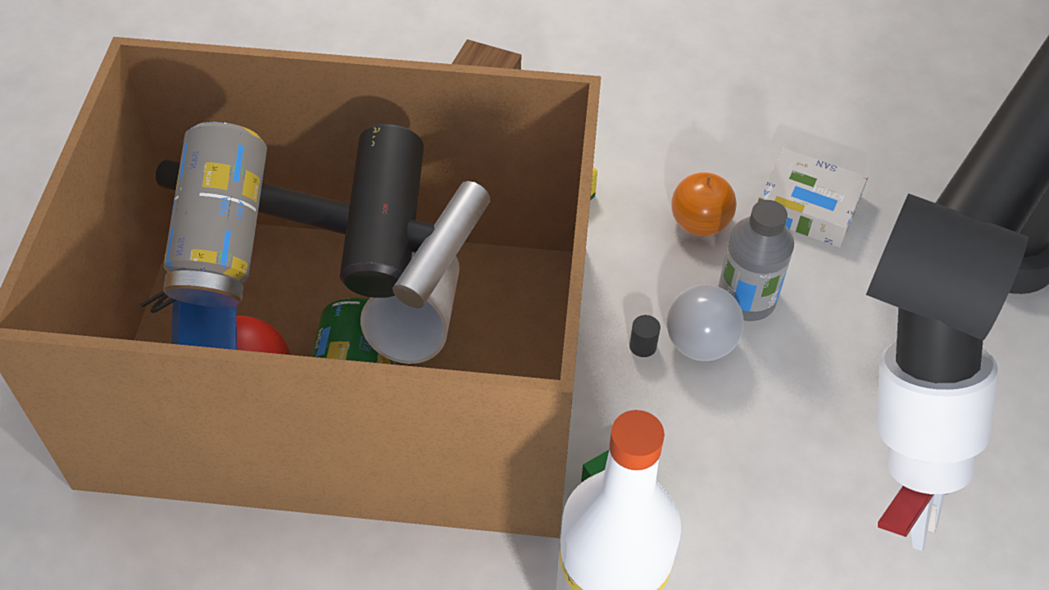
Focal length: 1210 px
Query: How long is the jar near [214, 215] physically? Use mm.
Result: Approximately 138 mm
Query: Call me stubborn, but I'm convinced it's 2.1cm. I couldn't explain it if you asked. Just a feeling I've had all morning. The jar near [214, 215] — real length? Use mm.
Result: Approximately 138 mm
